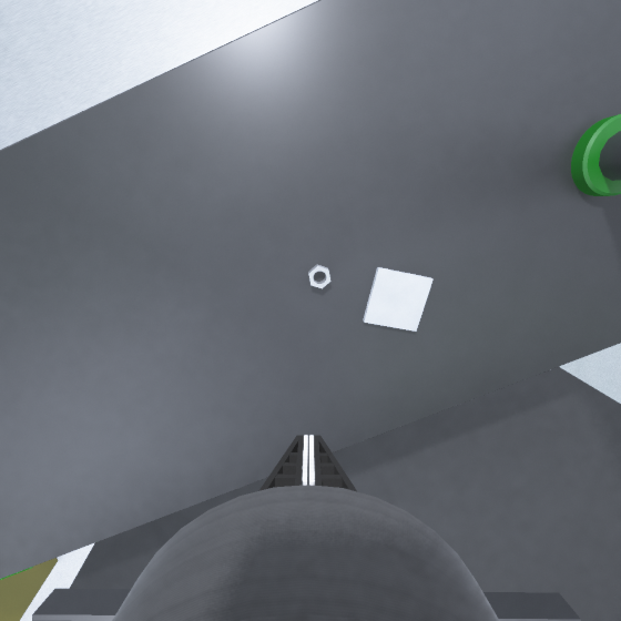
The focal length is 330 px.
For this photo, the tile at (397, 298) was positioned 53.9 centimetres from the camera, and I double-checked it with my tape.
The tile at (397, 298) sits 53.9 centimetres from the camera.
